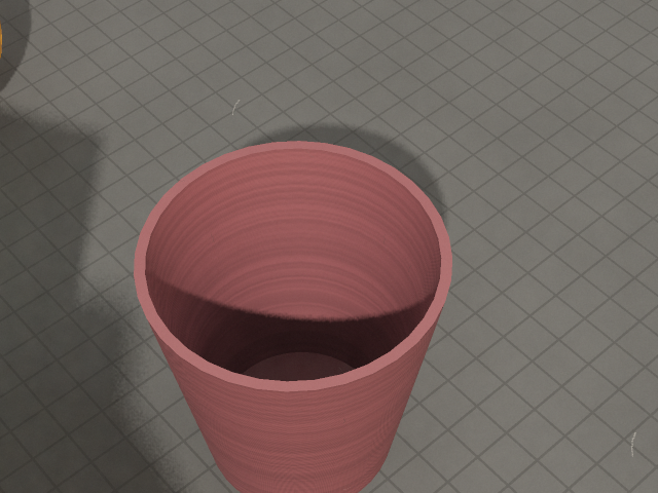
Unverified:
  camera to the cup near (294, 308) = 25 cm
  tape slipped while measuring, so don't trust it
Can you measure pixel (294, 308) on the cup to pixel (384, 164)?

~7.1 cm

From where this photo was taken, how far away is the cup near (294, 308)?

~39.5 cm

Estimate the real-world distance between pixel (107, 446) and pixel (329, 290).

~8.8 cm

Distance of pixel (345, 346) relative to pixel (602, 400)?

~8.7 cm

